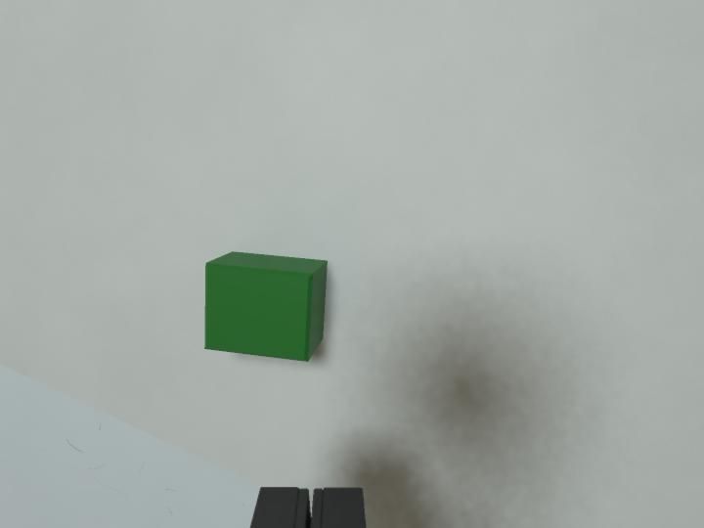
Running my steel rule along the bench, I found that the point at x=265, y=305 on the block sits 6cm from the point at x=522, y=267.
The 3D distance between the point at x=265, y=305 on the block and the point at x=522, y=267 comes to 6cm.
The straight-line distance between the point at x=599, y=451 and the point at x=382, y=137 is 9cm.
